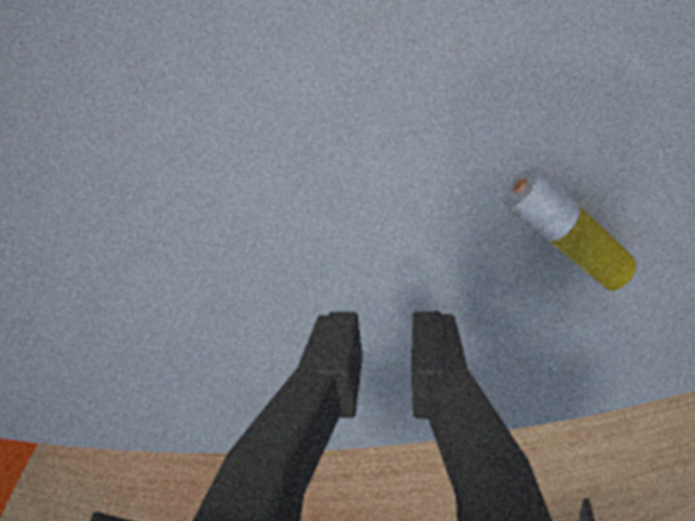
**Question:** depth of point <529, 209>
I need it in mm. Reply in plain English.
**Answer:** Relative to the camera, point <529, 209> sits at a depth of 176 mm.

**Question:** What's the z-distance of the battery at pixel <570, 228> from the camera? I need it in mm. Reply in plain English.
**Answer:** The z-distance from the camera to the battery at pixel <570, 228> is 178 mm.

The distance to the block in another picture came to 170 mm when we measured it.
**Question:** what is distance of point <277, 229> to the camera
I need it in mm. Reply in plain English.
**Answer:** The depth of point <277, 229> is 219 mm.

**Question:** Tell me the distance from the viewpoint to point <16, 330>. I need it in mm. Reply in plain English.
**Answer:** The range from the camera to point <16, 330> is 292 mm.

